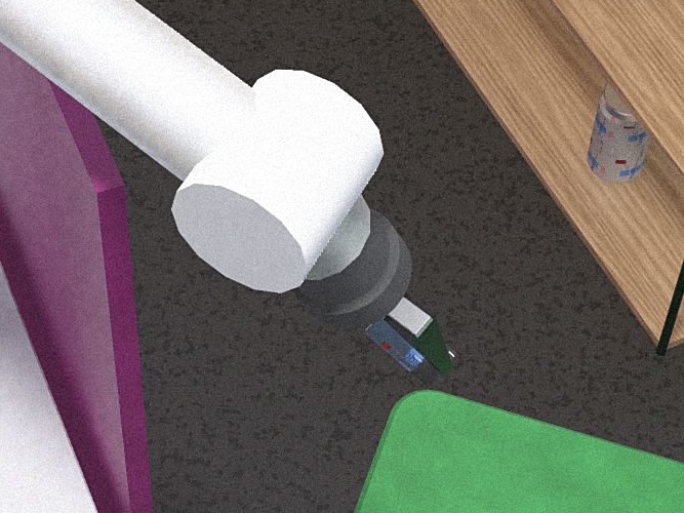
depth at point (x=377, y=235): 1.31 m.
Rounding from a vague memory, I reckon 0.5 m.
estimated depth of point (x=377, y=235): 1.31 m.
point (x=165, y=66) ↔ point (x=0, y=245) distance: 0.91 m.
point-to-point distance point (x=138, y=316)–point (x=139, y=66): 1.46 m.
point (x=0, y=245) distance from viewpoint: 2.1 m.
